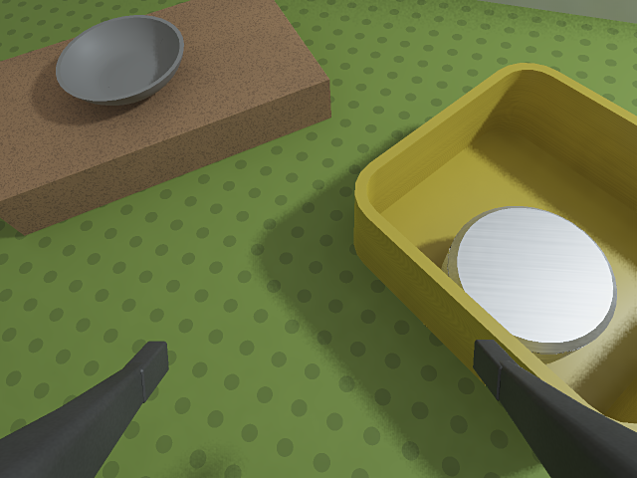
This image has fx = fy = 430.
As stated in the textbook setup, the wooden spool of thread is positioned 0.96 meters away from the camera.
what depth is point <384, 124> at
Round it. 0.33 meters
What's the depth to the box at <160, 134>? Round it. 0.29 meters
